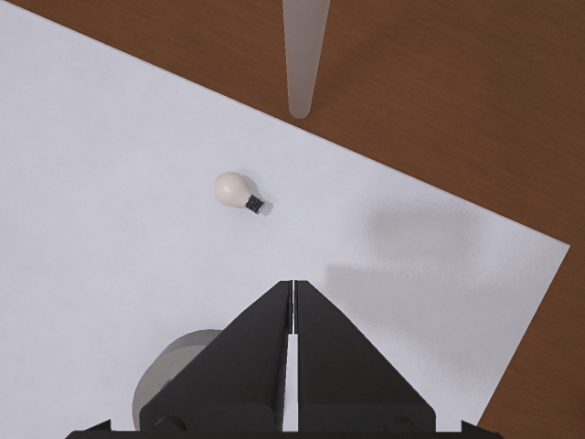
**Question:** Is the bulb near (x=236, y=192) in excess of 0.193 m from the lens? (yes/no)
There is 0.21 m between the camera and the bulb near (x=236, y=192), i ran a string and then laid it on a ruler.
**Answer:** Yes

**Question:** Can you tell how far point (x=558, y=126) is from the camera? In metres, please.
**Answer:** 1.234 m

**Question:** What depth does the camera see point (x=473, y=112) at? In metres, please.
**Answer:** 1.231 m

